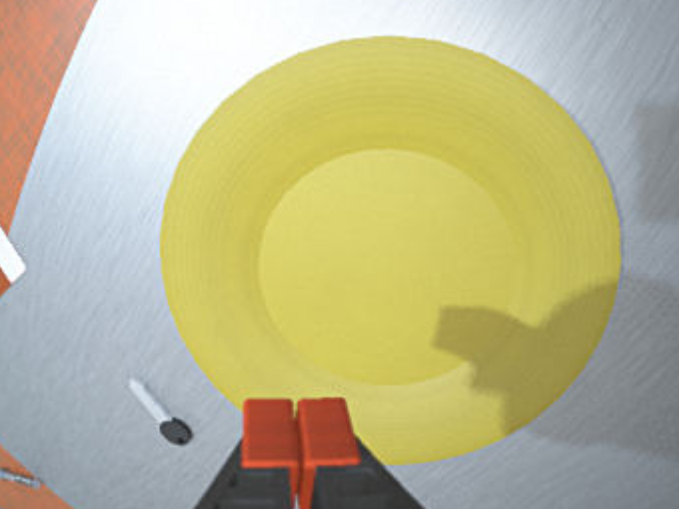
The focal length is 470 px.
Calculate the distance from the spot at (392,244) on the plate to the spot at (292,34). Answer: approximately 0.083 m
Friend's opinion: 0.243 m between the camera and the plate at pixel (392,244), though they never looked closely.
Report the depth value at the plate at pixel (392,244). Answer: approximately 0.171 m
